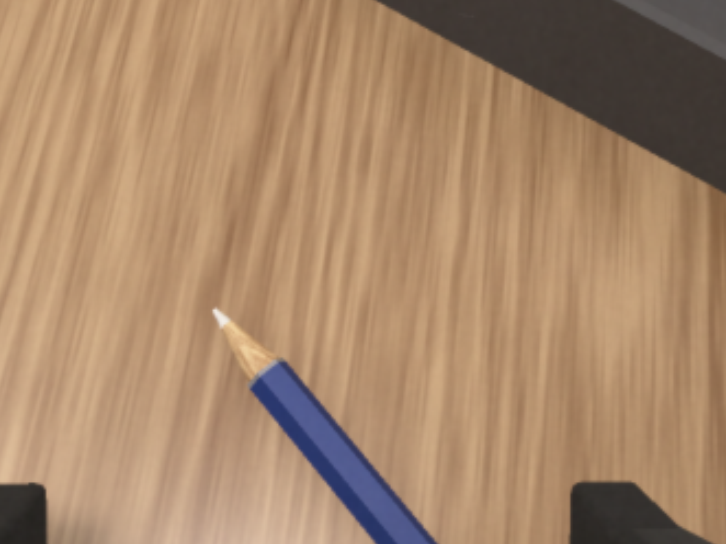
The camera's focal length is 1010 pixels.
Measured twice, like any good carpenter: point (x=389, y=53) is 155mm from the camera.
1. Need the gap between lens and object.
155mm.
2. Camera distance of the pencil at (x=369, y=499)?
Approximately 124mm.
